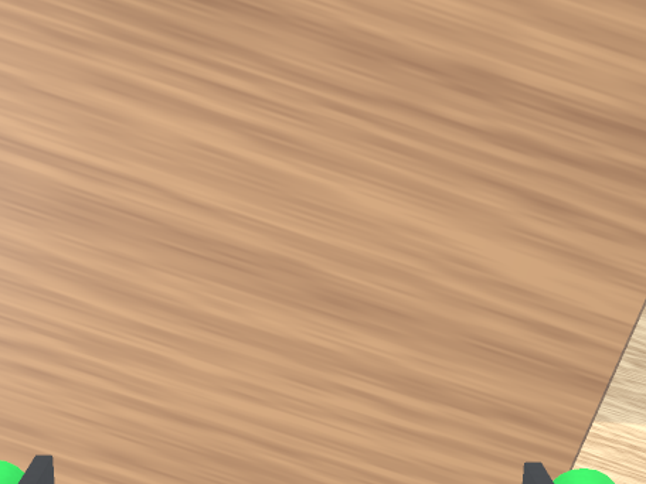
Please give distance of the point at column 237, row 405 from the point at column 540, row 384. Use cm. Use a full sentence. The segment joining the point at column 237, row 405 and the point at column 540, row 384 has a length of 11.5 cm.
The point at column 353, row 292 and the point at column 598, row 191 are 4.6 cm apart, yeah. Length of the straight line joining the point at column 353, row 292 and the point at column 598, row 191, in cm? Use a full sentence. From the point at column 353, row 292 to the point at column 598, row 191 it is 4.6 cm.
